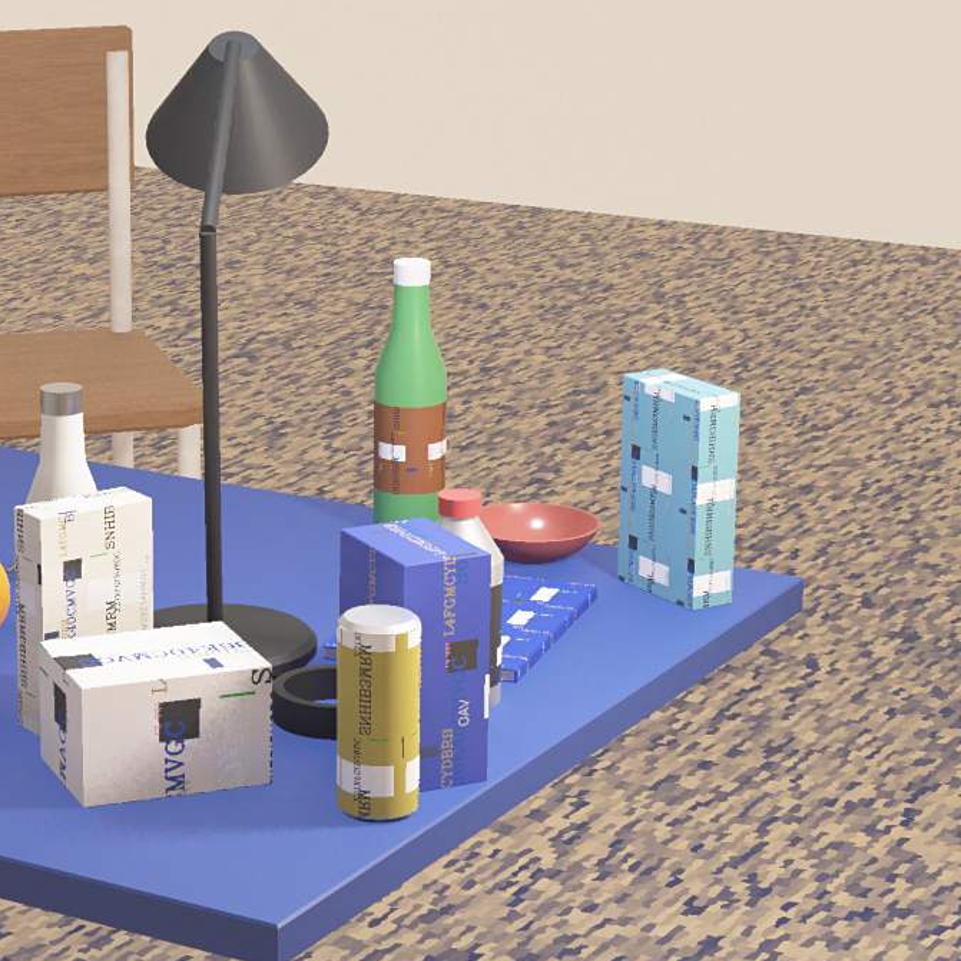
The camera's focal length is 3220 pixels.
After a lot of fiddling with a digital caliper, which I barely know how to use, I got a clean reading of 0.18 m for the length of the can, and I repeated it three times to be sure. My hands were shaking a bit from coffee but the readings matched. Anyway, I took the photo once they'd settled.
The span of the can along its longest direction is 0.18 m.
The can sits 2.62 m from the camera.
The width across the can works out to 0.07 m.
